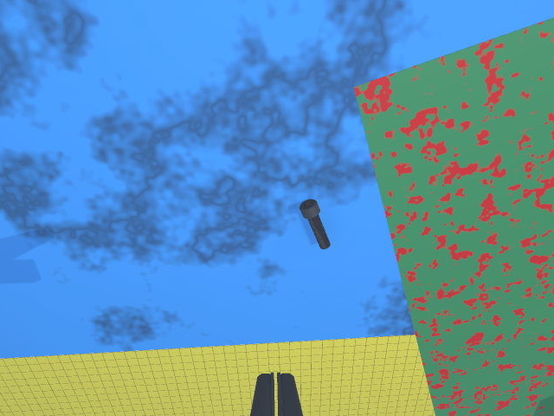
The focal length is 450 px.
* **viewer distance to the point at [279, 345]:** 1.45 m
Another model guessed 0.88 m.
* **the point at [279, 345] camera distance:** 1.45 m
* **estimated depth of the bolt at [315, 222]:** 0.23 m
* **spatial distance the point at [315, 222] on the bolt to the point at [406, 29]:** 0.1 m
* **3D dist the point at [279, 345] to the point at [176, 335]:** 1.23 m
